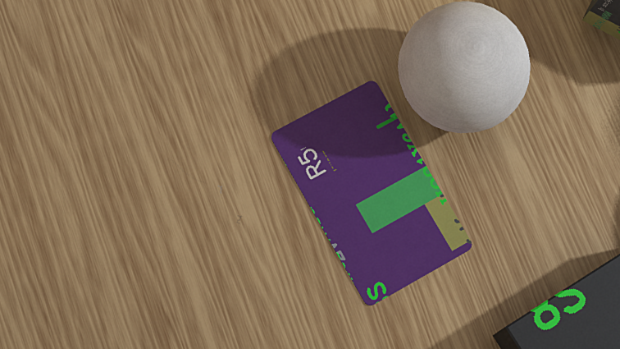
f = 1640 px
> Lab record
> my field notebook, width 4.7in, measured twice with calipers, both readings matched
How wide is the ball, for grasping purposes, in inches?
Looks like 2.2in.
